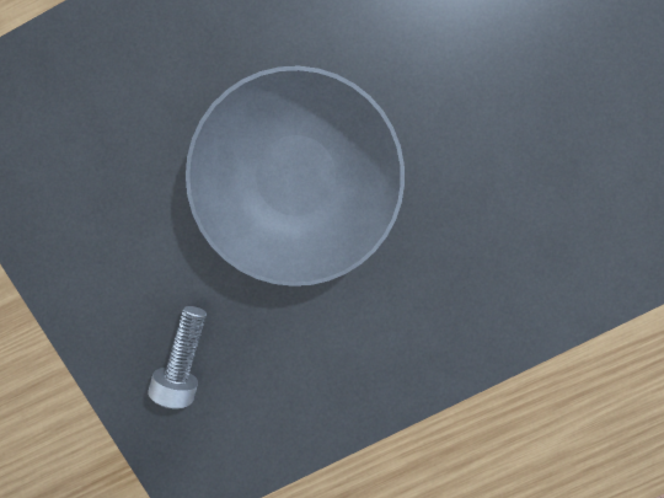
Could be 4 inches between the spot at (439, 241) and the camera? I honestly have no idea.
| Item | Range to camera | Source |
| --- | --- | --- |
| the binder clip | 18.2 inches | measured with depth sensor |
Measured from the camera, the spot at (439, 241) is 18.1 inches away.
